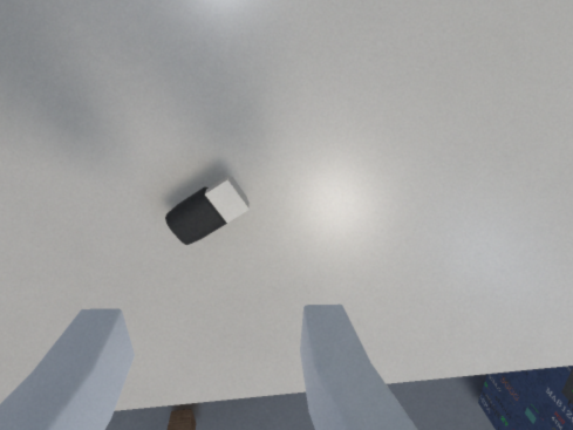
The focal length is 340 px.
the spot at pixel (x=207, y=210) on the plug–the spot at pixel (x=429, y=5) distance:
0.104m.
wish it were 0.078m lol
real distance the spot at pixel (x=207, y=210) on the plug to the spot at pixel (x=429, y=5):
0.104m.
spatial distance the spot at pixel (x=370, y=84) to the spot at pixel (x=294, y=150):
0.036m.
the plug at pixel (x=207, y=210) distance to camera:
0.129m.
